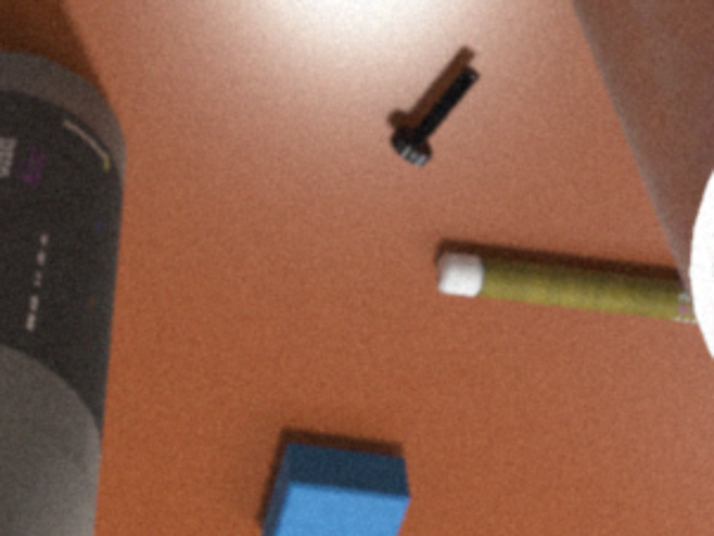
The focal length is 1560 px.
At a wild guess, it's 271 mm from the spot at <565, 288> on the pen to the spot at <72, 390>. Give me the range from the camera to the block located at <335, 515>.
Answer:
378 mm
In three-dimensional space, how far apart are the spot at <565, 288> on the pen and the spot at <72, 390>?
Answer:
136 mm
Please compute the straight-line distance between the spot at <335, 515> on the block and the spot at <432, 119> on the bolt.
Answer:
108 mm
